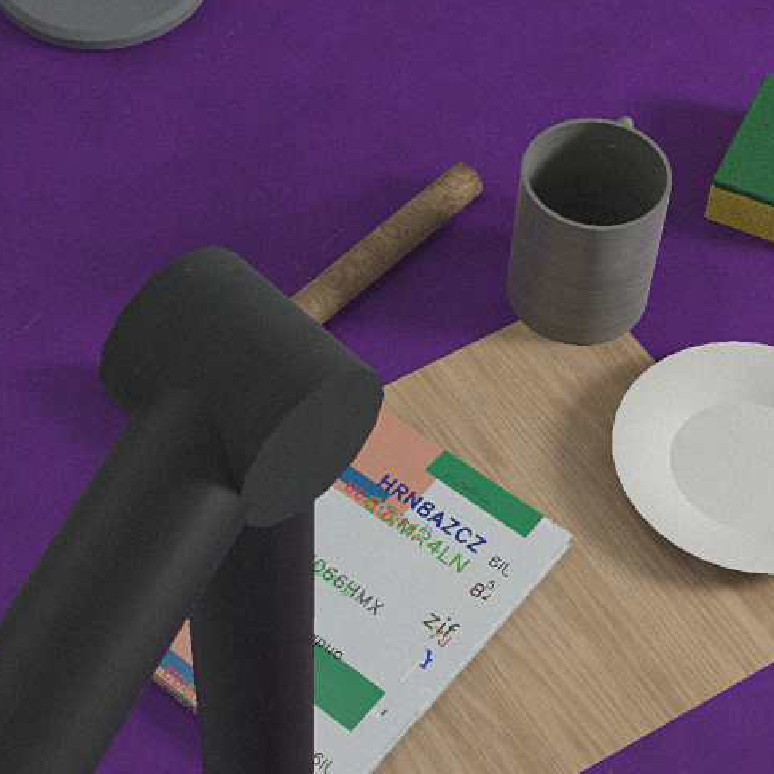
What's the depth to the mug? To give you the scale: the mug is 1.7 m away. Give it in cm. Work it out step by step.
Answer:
Depth ≈ 170.0 cm (from the question)
No estimate is needed, so the answer is 170.0 cm.
